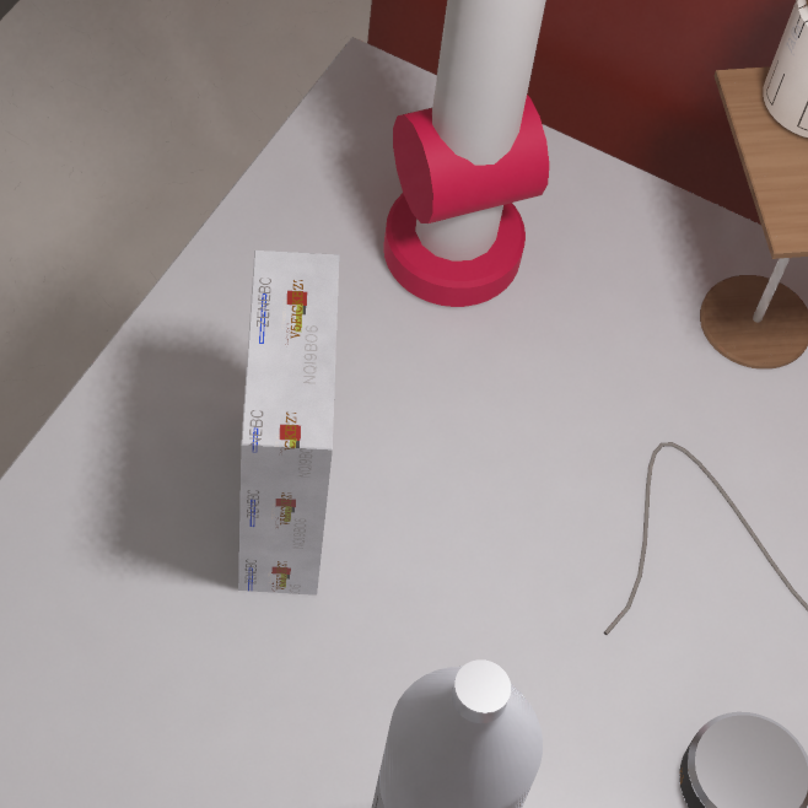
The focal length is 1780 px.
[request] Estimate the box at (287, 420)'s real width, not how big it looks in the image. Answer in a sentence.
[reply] It's about 57 mm across.
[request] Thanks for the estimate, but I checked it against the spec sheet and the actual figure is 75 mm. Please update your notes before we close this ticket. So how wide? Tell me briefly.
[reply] From what you told me, 75 mm.
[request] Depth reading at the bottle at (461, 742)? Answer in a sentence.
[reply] The camera is 1278 mm from the bottle at (461, 742).
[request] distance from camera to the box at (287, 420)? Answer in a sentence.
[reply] The camera is 1510 mm from the box at (287, 420).
